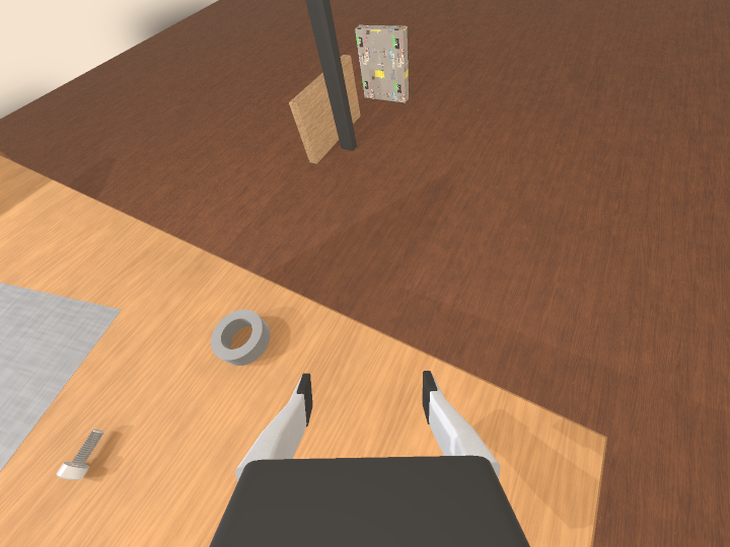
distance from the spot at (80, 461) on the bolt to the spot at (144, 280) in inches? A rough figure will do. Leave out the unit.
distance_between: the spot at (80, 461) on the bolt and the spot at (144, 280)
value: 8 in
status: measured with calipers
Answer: 8
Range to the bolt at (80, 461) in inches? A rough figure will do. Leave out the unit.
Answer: 10
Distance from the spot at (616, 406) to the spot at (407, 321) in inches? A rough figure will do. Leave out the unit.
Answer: 28
